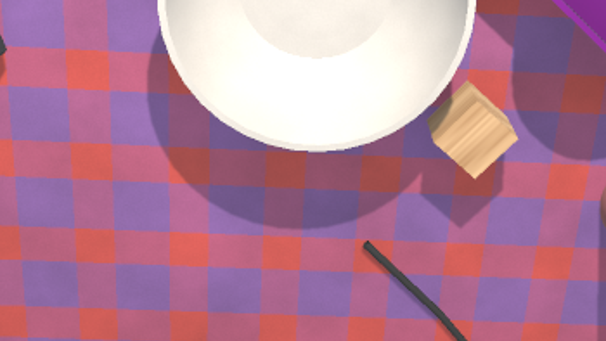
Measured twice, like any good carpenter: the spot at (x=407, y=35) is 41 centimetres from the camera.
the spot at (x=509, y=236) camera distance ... 46.6 centimetres
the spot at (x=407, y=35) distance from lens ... 41 centimetres
